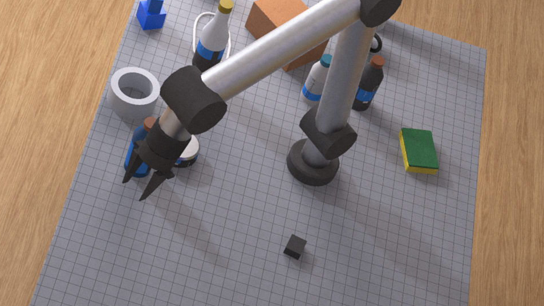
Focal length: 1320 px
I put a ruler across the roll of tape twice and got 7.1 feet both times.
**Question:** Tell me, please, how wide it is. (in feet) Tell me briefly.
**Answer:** 7.1 feet can't be right. It looks like about 0.3 feet.

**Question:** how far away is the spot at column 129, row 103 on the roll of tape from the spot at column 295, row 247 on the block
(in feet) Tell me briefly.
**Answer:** approx 1.5 feet

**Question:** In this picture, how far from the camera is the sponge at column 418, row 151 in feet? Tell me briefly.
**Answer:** The camera is 9.6 feet from the sponge at column 418, row 151.

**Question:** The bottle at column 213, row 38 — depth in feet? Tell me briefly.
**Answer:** I'd estimate 9.2 feet.

